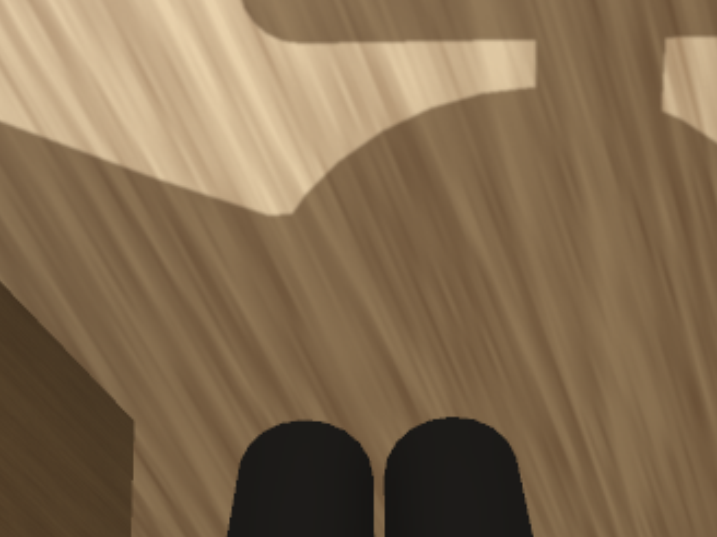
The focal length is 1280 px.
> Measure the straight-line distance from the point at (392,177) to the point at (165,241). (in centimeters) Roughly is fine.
Around 3 cm, point to point.
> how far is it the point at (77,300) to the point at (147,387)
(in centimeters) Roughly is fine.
Around 2 cm, point to point.
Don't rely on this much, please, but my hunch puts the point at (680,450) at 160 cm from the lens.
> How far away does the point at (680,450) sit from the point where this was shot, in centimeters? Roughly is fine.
Close to 22 cm.
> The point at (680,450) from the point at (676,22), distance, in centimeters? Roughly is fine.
Estimated: 8 cm.
